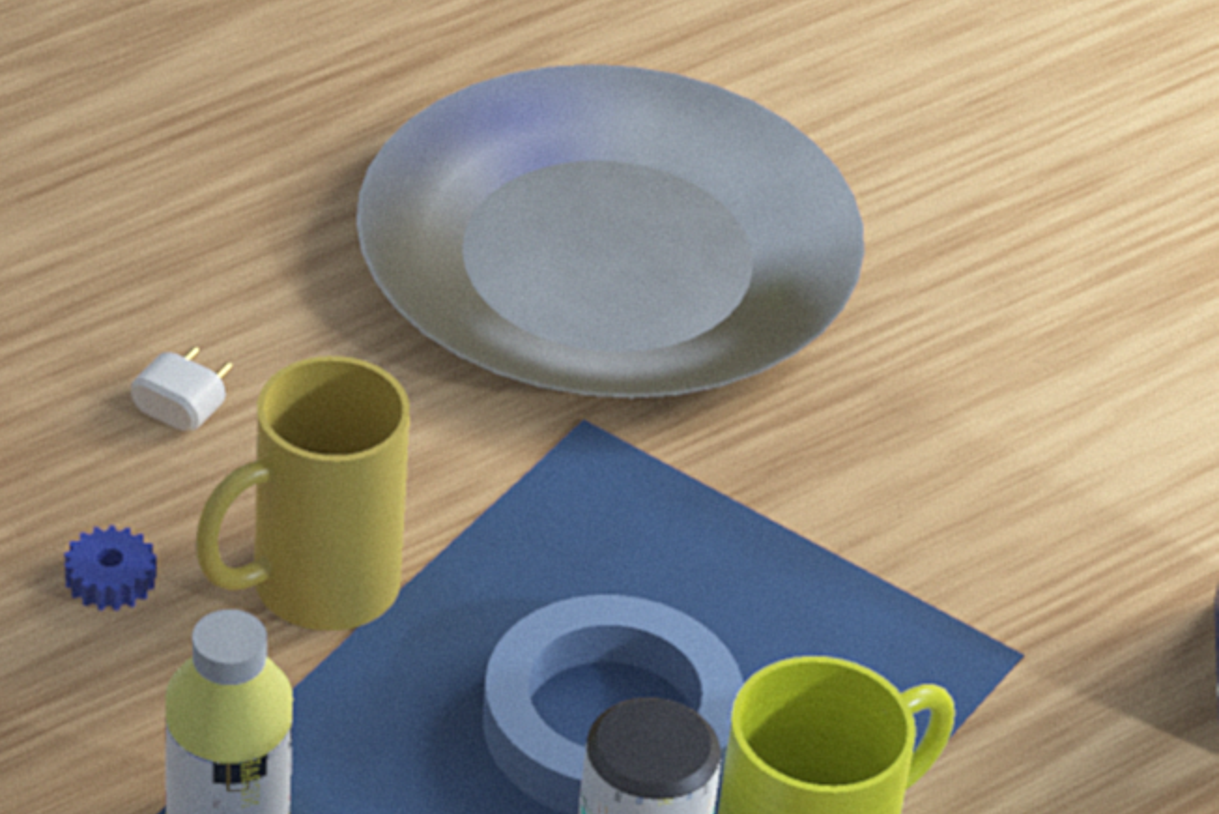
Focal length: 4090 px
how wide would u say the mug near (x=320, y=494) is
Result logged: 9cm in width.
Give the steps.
True size = 9.0 cm, as given
No estimate is needed, so the answer is 9.0 cm.
